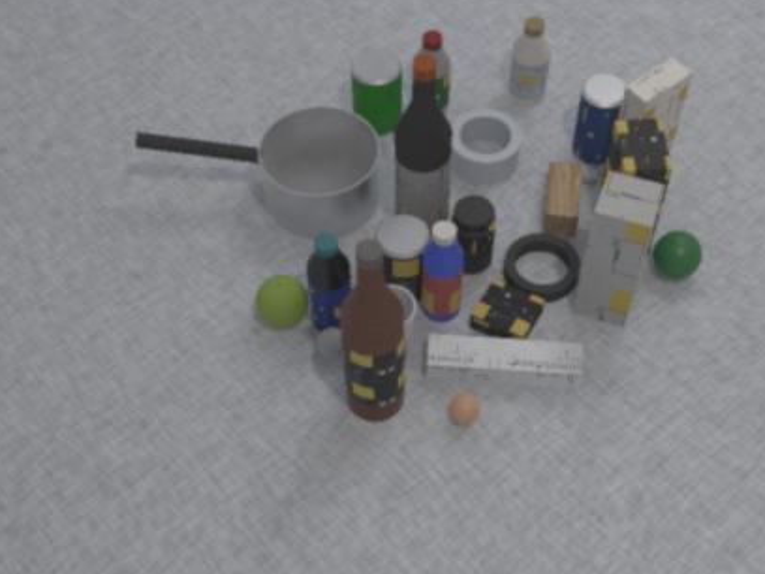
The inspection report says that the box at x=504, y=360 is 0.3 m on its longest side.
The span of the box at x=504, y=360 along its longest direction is 0.3 m.
